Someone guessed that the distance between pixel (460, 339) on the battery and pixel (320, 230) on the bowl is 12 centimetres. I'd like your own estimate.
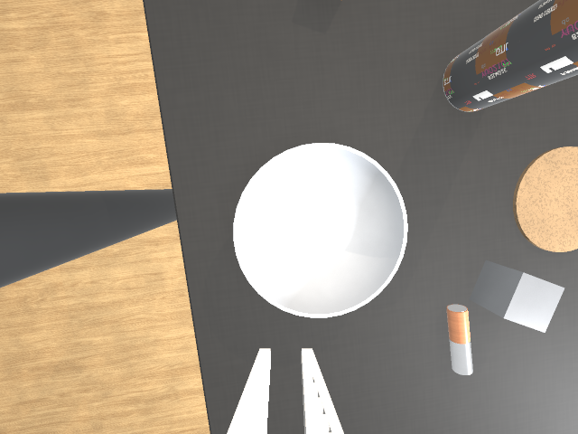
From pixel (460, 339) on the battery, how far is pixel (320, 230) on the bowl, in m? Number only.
0.171
